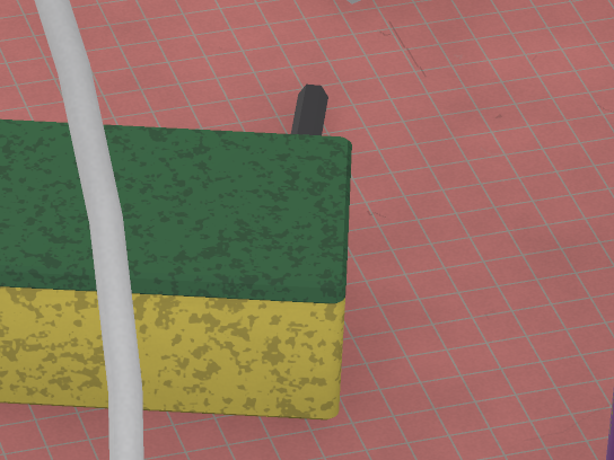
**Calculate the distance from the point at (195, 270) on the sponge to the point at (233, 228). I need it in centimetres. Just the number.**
1.7

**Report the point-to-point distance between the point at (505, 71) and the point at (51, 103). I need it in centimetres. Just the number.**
11.2

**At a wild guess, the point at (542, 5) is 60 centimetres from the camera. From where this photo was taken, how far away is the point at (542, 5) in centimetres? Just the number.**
109.3

